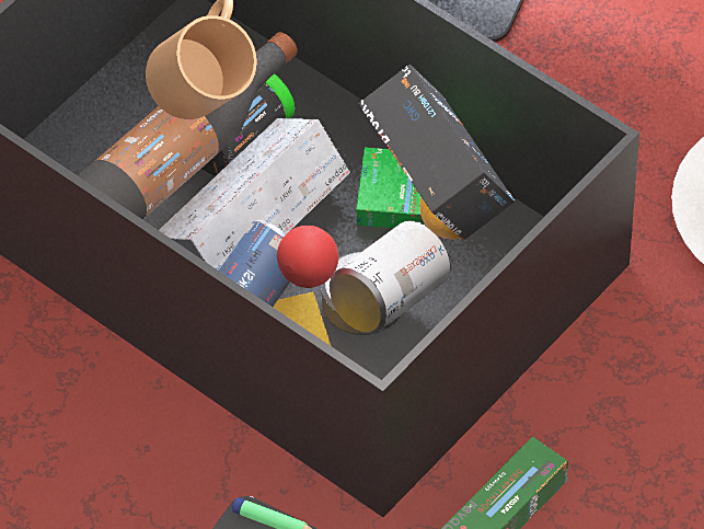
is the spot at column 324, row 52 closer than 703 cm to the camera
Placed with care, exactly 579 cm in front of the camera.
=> yes
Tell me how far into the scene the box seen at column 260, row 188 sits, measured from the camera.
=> The depth is 558 cm.
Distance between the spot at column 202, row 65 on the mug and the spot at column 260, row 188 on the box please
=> 18 cm
